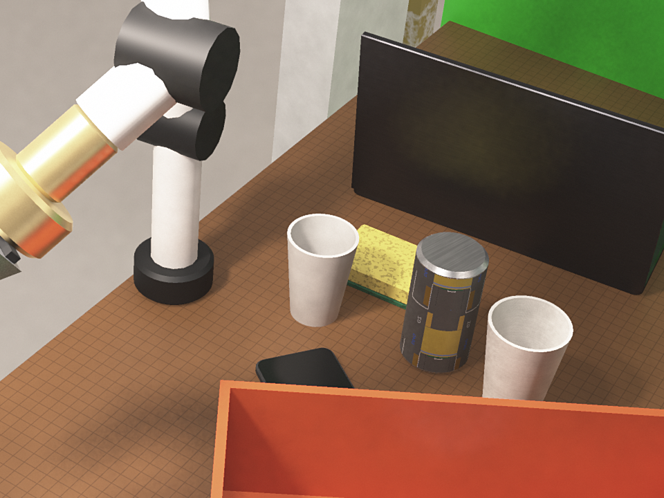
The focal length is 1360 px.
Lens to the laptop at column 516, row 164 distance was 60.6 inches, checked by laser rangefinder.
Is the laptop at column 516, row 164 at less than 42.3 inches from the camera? no
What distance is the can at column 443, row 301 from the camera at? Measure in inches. That's 54.3 inches.
